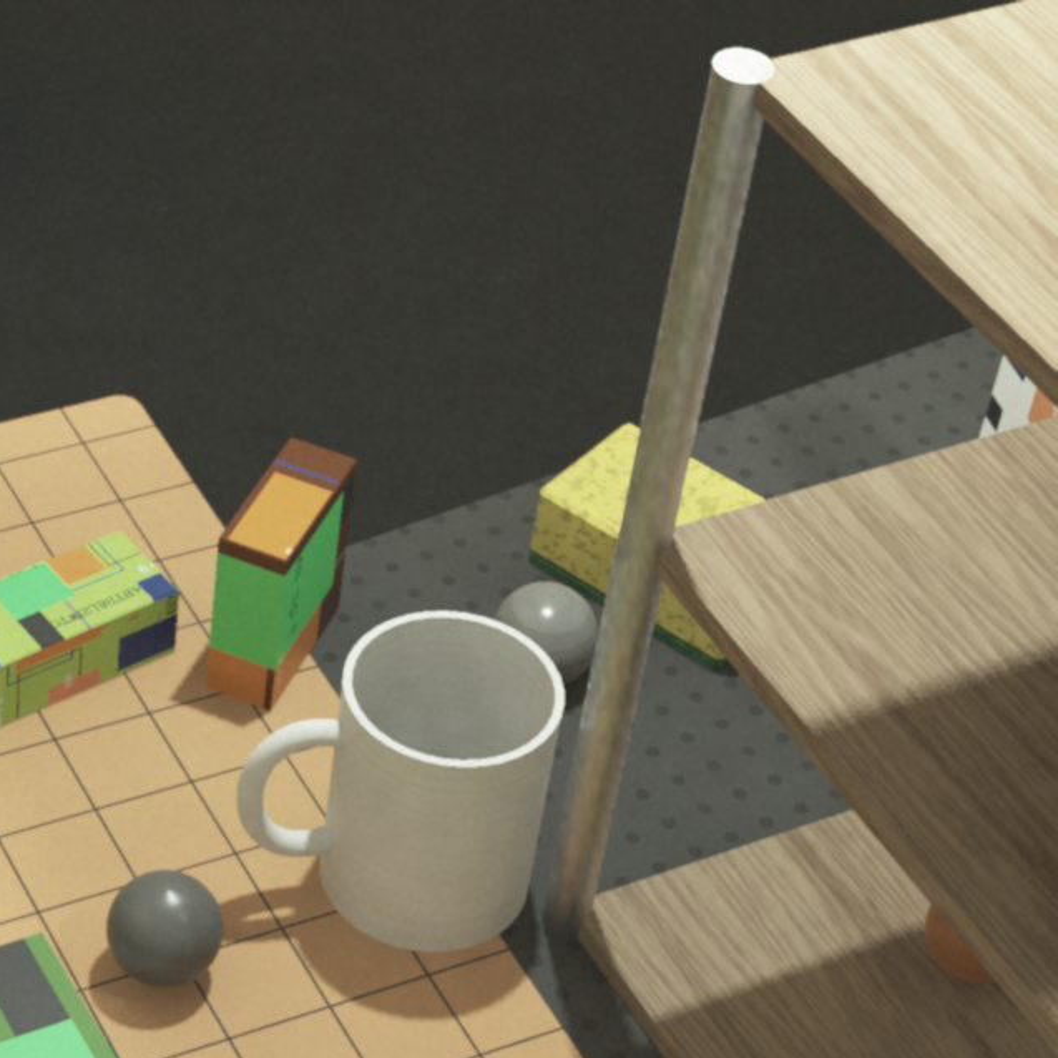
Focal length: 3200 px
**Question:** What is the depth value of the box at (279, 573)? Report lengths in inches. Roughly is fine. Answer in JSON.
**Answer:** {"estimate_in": 48}

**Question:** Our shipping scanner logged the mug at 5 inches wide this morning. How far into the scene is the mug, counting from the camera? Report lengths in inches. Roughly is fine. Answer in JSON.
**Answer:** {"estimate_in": 46}

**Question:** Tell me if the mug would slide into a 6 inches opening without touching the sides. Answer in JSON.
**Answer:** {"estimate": true}

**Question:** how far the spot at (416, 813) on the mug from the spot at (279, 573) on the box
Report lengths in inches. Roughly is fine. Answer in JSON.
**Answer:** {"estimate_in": 5}

